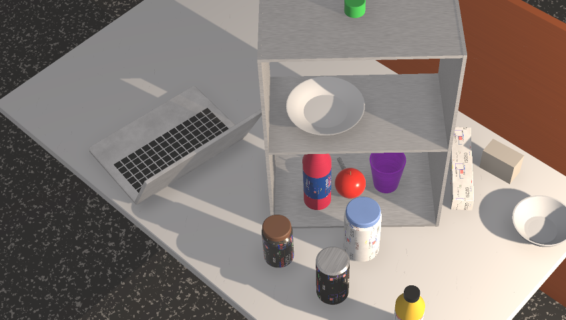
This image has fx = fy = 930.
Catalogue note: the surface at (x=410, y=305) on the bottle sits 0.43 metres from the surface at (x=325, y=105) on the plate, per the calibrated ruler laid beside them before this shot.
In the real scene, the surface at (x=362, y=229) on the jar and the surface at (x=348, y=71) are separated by 0.56 metres, point to point.
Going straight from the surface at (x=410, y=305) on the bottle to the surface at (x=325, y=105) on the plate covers 0.43 metres.
